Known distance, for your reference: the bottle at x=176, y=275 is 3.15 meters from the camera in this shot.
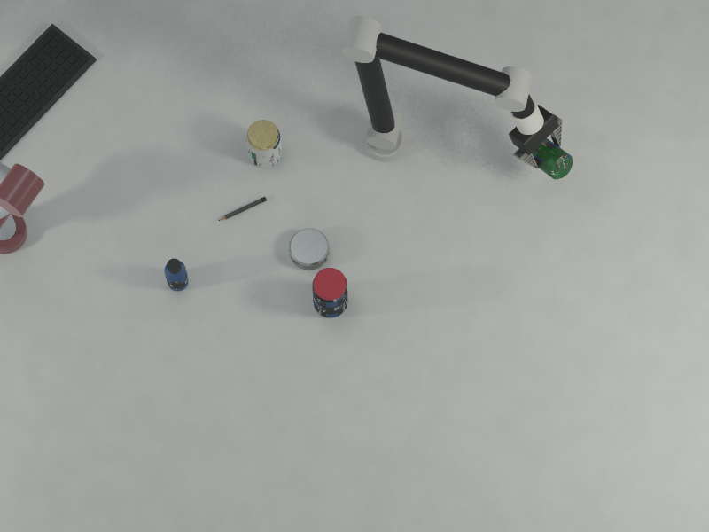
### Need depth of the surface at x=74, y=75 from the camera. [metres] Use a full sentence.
Relative to the camera, the surface at x=74, y=75 sits at a depth of 3.31 meters.

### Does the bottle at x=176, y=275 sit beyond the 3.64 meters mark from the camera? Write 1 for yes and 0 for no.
0

